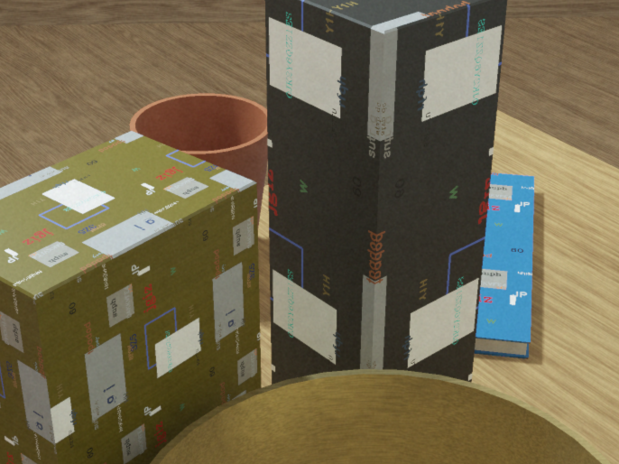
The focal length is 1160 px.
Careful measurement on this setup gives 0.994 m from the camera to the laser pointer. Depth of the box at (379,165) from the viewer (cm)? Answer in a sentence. The z-distance from the camera to the box at (379,165) is 44.1 cm.
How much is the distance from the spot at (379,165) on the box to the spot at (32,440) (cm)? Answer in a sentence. The straight-line distance between the spot at (379,165) on the box and the spot at (32,440) is 16 cm.
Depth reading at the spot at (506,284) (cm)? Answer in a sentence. Along the camera's viewing axis, the spot at (506,284) is 64.6 cm out.
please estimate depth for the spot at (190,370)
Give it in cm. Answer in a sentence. The camera sees the spot at (190,370) at a depth of 42.4 cm.
